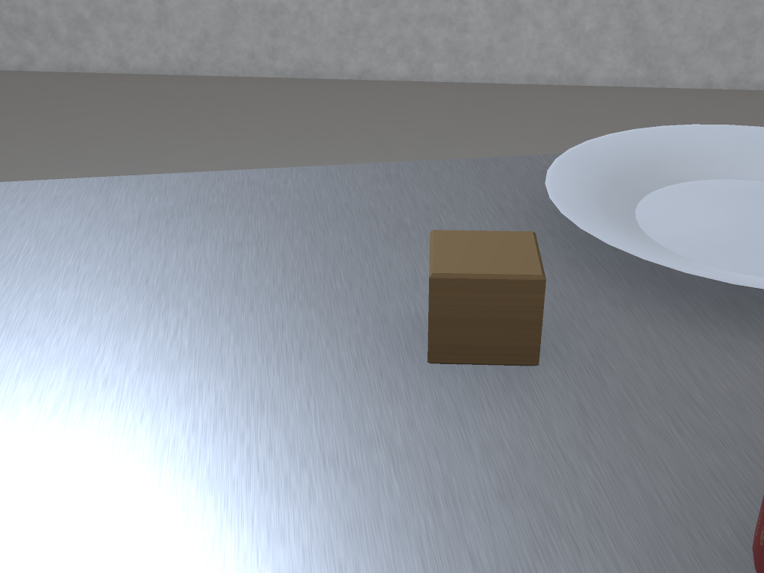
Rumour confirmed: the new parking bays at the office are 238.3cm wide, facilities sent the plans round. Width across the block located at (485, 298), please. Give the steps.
Depth ≈ 30.7 cm
Edge pixels: (429, 296), (544, 299)
Span in the image = √((544 - 429)² + (299 - 296)²) = 115 px
Focal length ≈ 920 px
Physical span = depth · span in the image / focal length = 30.7 · 115 / 920 = 3.8 cm
